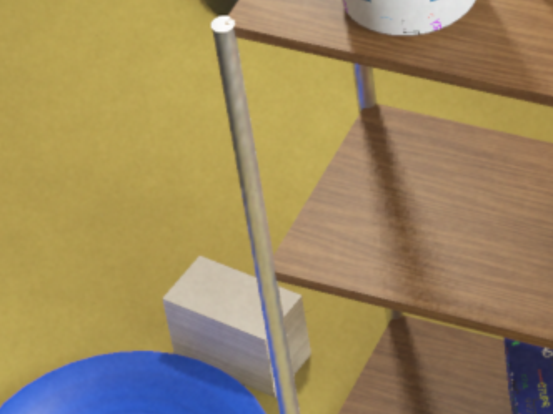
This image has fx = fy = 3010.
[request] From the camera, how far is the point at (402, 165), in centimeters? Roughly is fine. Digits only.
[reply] 193
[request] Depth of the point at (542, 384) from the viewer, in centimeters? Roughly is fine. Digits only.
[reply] 196
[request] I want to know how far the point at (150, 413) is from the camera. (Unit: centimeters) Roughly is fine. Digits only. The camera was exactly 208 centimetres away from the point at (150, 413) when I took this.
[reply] 208
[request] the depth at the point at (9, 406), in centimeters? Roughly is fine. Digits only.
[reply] 208
